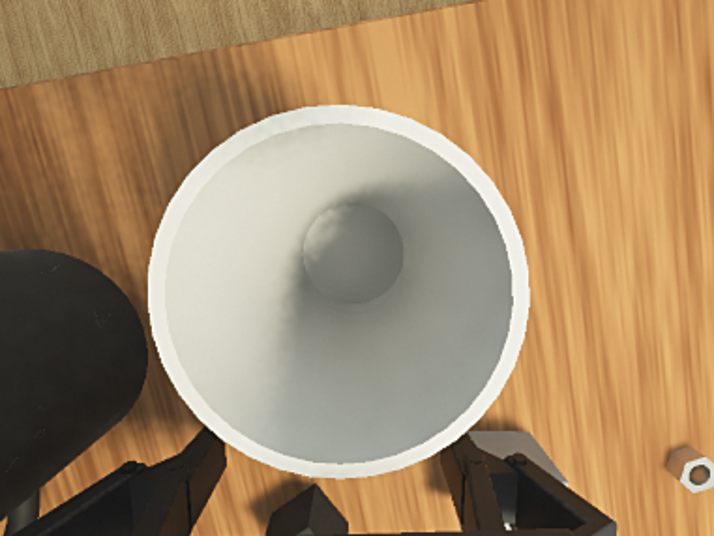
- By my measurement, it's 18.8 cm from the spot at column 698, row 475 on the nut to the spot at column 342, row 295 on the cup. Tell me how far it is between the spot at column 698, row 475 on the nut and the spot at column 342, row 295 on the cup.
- 18.8 cm
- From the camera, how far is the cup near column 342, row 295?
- 16.1 cm
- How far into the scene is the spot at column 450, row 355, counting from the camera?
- 8.8 cm
